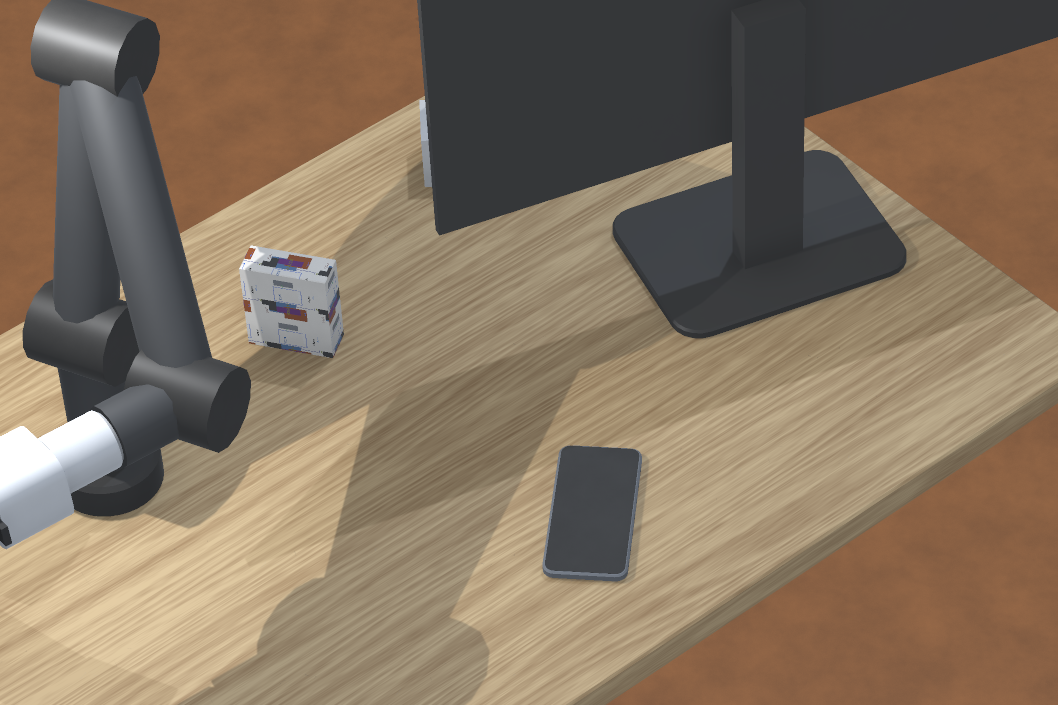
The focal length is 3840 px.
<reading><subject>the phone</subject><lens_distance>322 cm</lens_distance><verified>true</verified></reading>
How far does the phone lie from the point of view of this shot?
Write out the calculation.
Distance from the camera = 322.0 cm, as given
No estimate is needed, so the answer is 322.0 cm.
